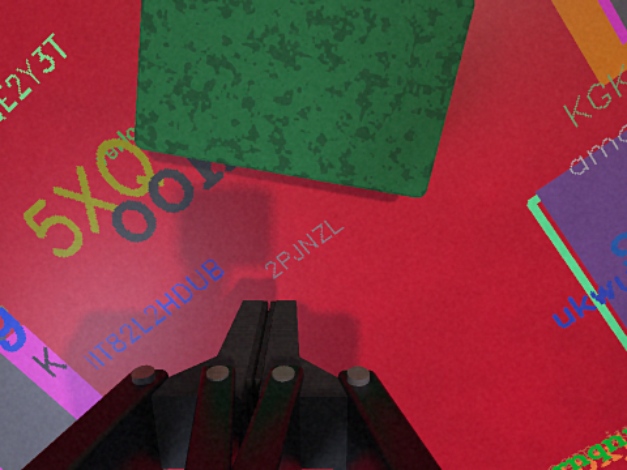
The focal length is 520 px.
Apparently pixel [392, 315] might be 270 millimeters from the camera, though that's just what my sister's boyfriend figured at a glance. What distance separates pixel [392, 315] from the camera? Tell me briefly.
The camera sees pixel [392, 315] at a depth of 223 millimeters.

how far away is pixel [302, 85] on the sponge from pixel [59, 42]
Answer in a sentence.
The distance from pixel [302, 85] on the sponge to pixel [59, 42] is 97 millimeters.

